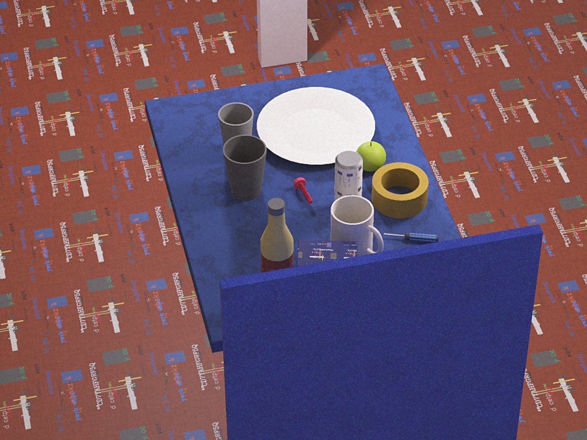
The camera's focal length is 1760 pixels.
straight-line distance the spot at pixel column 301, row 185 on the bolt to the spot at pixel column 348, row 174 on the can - 0.5 feet.
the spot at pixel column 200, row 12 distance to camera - 16.8 feet.
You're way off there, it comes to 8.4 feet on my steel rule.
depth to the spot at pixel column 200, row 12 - 8.4 feet.
